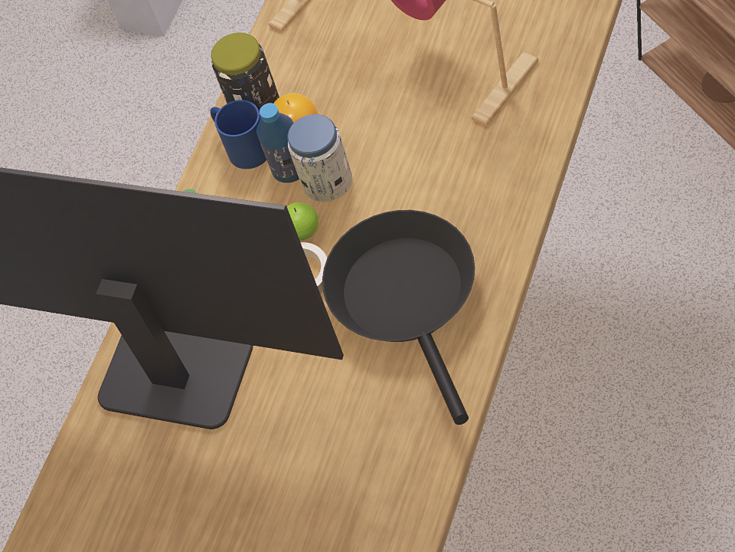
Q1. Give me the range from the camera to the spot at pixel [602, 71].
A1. It's 3.37 m away.

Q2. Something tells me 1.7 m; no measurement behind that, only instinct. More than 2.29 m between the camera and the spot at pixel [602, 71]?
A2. Yes

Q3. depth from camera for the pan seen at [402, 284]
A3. It's about 2.31 m away.

